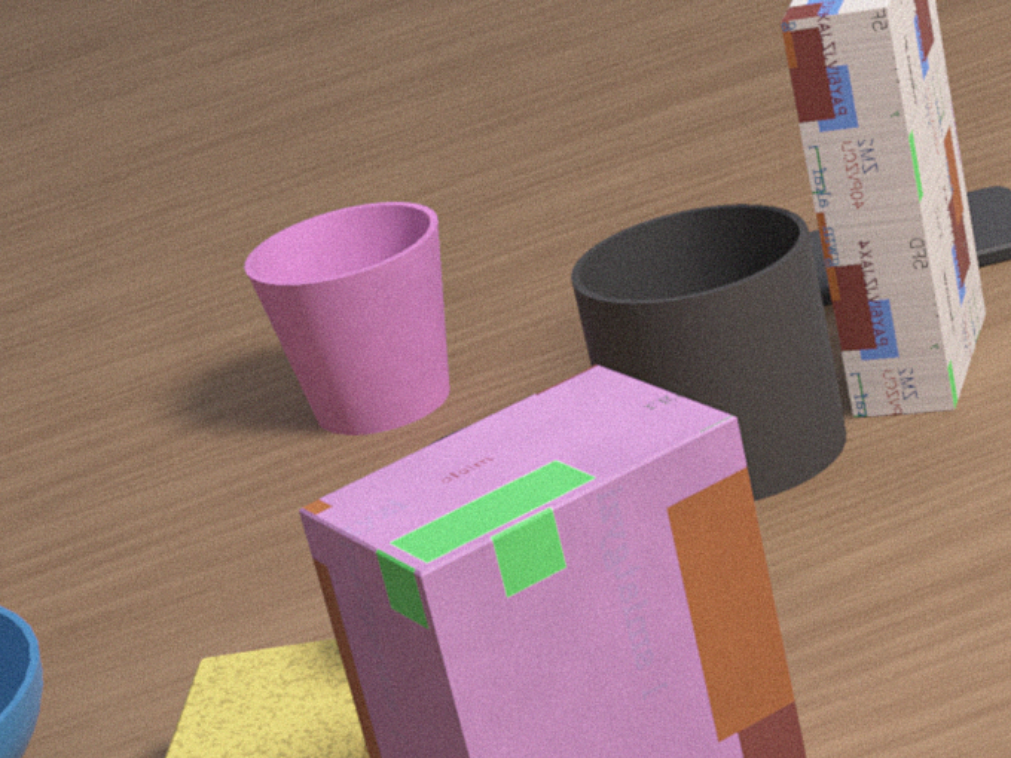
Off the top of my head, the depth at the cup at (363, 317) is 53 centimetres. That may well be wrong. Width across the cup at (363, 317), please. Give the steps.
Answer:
Distance from the camera ≈ 114.1 cm
Opposite edges: (277, 337), (442, 304)
Apparent size = √((442 - 277)² + (337 - 304)²) = 168 px
Focal length ≈ 2740 px
True size = distance from the camera · apparent size / focal length = 114.1 · 168 / 2740 = 7.0 cm
